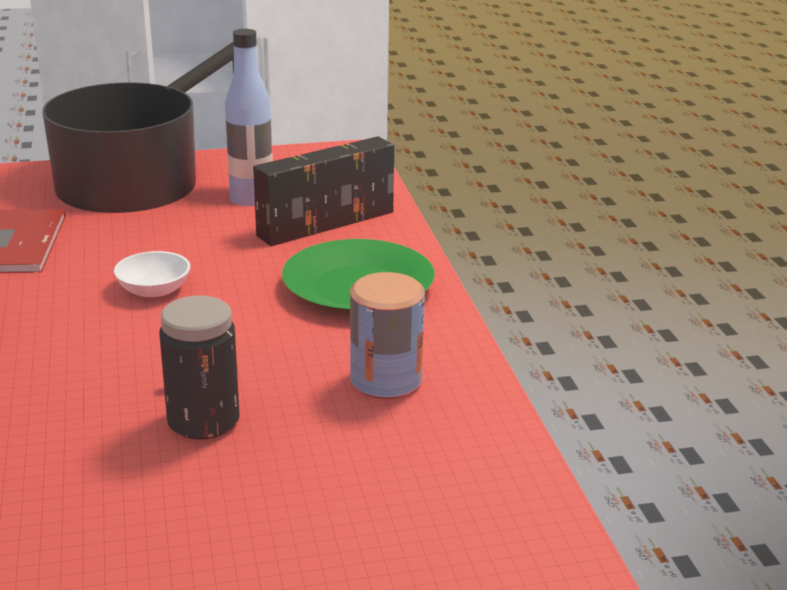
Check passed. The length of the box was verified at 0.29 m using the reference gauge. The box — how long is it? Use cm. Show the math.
True size ≈ 29.0 cm, as given
There's nothing to calculate: the length is 29.0 cm.
